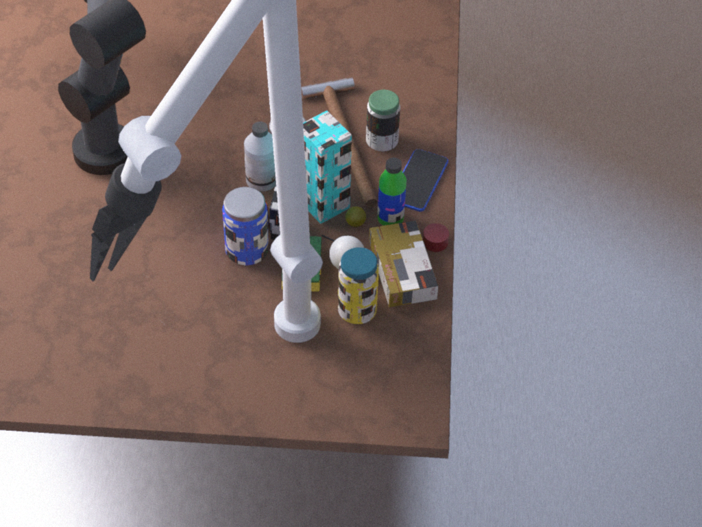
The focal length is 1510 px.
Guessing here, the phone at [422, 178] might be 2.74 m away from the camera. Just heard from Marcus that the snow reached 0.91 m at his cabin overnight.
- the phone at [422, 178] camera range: 2.98 m.
